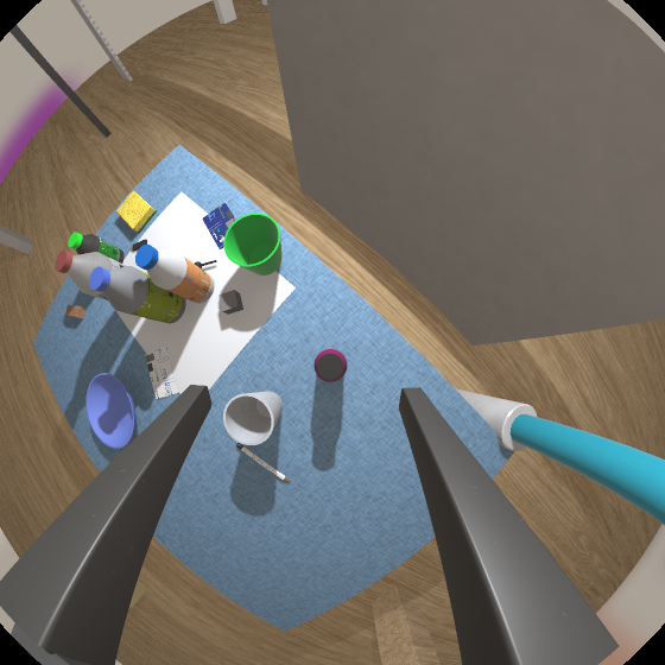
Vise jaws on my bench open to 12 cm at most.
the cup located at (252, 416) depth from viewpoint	38.7 cm
